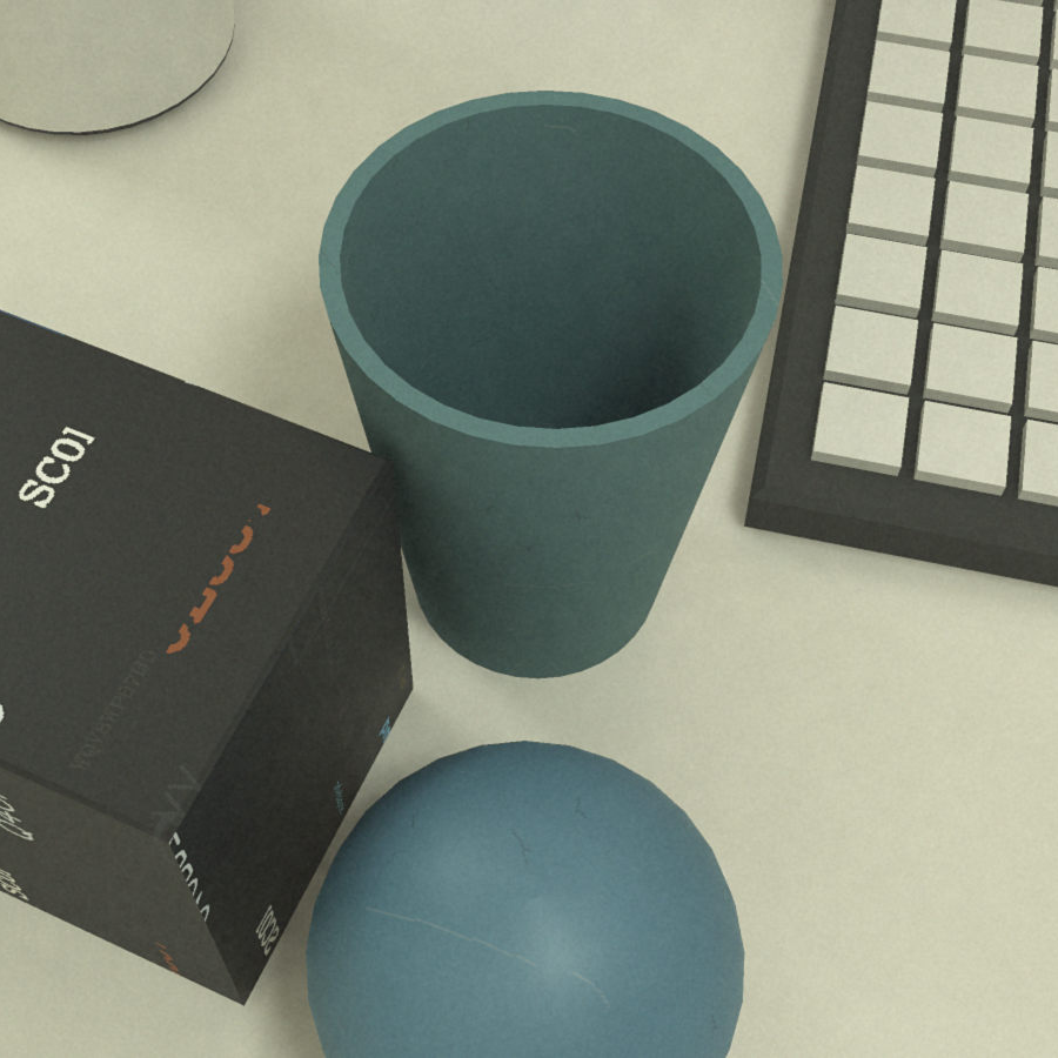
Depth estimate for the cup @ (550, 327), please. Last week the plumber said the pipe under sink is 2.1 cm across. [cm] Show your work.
Real size: about 8.9 cm
Opposite edges: (414, 588), (622, 100)
Size in the image = sqrt((622 - 414)^2 + (588 - 100)^2) = 530 px
Focal length: about 1640 px
Distance from the camera = focal length * real size / size in the image = 1640 * 8.9 / 530 = 27.5 cm
